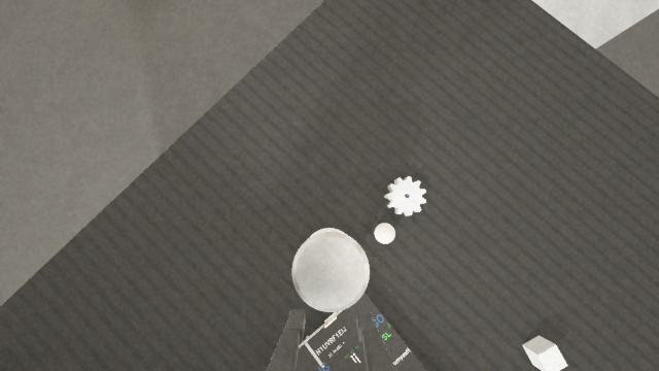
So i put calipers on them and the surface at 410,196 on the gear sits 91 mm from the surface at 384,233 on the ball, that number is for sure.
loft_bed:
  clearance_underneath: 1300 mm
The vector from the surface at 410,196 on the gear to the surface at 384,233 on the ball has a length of 91 mm.
